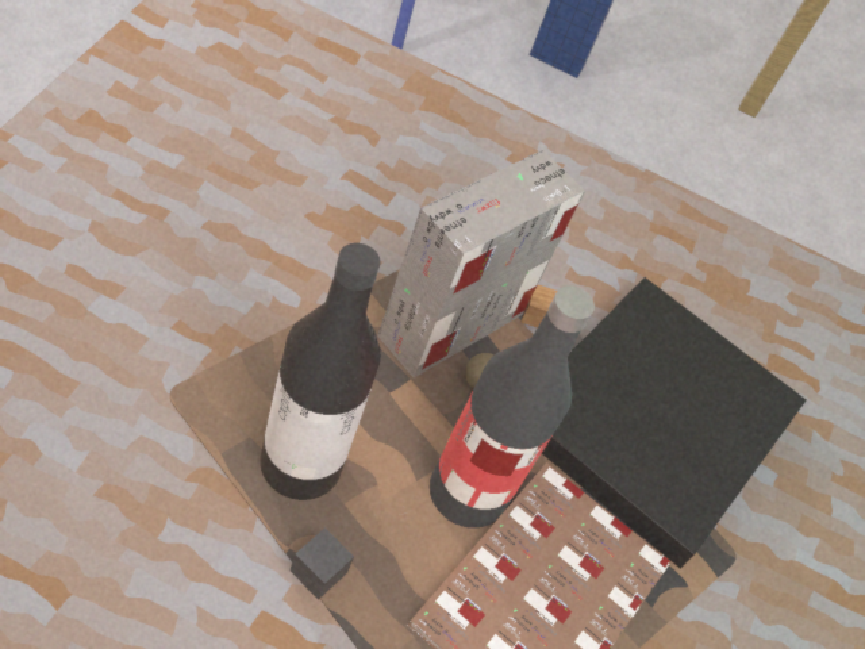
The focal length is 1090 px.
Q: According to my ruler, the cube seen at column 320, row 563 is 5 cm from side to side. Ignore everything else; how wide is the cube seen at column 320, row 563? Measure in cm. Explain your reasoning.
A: Real span = 5.0 cm (your figure)
No estimate is needed, so the answer is 5.0 cm.
